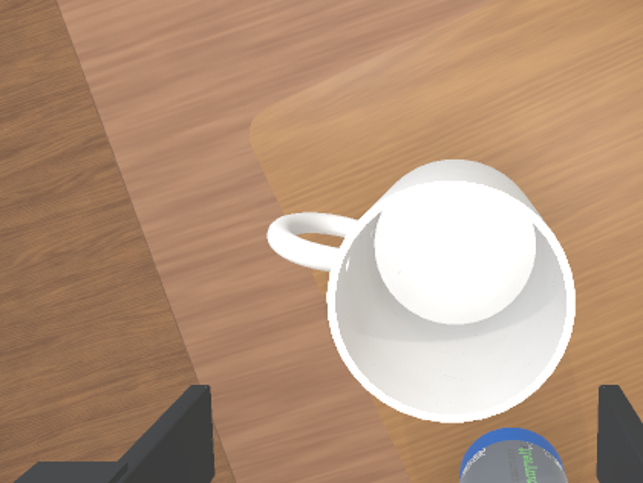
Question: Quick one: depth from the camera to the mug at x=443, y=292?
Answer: Approx. 35.9 cm

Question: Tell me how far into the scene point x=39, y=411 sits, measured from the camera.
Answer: Approx. 144.8 cm

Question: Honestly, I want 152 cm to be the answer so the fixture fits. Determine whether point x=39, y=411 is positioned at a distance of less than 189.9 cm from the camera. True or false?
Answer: True

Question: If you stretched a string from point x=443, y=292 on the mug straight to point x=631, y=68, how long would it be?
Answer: Approx. 15.1 cm

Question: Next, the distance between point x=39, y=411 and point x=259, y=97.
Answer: Approx. 125.7 cm

